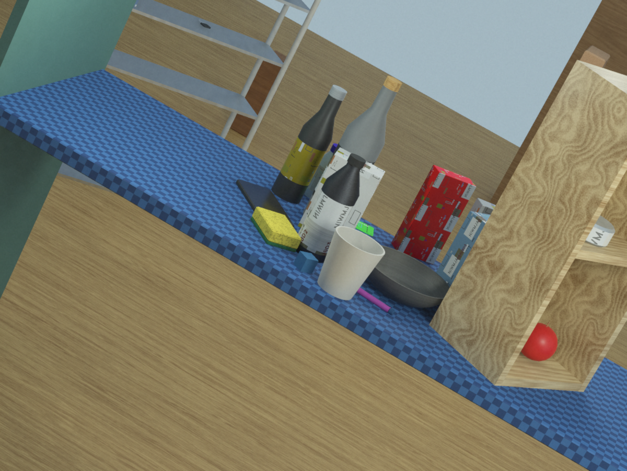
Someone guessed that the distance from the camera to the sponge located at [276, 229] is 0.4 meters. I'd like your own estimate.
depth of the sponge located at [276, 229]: 2.7 meters
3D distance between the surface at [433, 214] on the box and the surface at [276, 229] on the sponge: 0.4 meters
